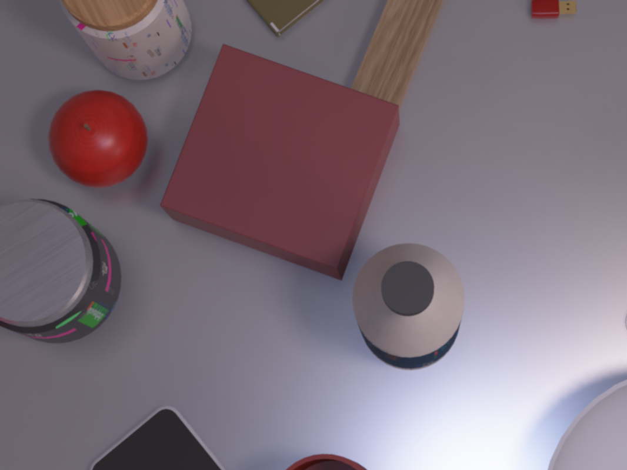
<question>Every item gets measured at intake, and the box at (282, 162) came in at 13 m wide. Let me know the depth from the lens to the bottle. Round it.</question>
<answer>91 cm</answer>
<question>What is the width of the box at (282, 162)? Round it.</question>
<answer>About 13 cm, going by the photo. Is 13 m a typo?</answer>
